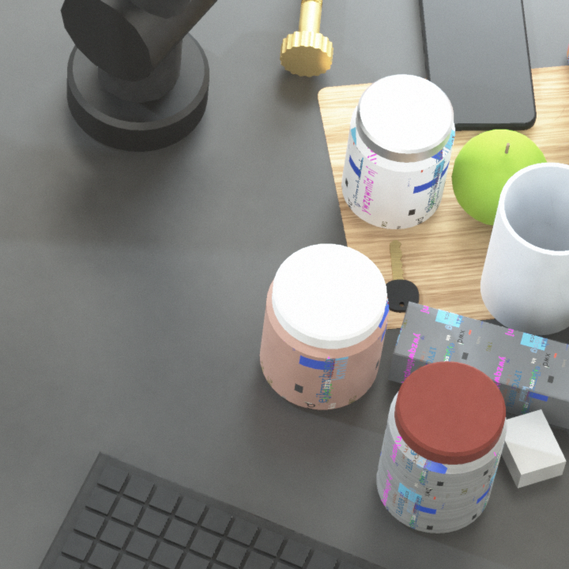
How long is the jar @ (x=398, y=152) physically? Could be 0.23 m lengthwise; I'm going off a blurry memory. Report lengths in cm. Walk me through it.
Depth ≈ 216.6 cm
Endpoints: (383, 227), (413, 75)
Span in the image = sqrt((413 - 383)^2 + (227 - 75)^2) = 155 px
Focal length ≈ 3080 px
True span = depth * span in the image / focal length = 216.6 * 155 / 3080 = 10.9 cm
